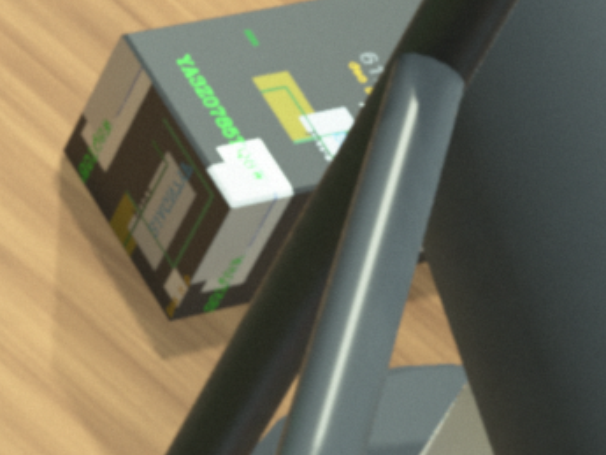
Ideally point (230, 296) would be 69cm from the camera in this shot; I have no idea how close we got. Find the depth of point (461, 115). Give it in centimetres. around 74.1cm
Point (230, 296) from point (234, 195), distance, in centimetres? around 3.4cm
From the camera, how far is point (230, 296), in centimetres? around 86.9cm
